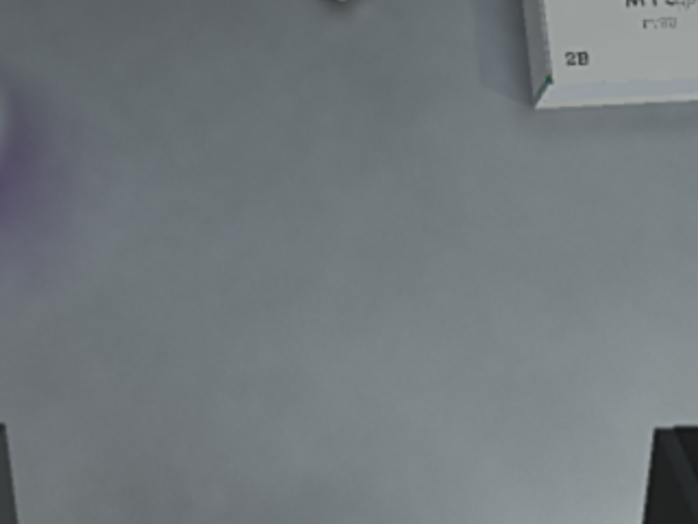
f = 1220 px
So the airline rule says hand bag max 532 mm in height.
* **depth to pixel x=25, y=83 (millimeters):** 363
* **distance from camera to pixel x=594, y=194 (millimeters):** 366
